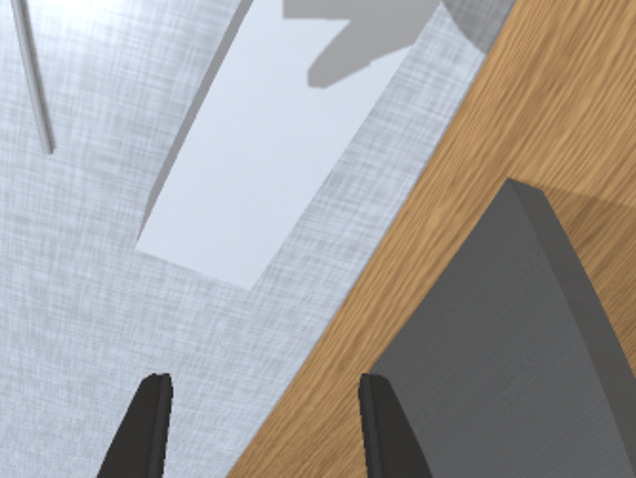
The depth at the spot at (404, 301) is 62.4 inches.
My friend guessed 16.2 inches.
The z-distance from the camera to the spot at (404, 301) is 62.4 inches.
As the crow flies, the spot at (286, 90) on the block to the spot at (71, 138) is 3.3 inches.
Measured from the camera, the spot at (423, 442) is 53.7 inches away.
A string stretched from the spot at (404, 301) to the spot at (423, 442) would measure 15.2 inches.
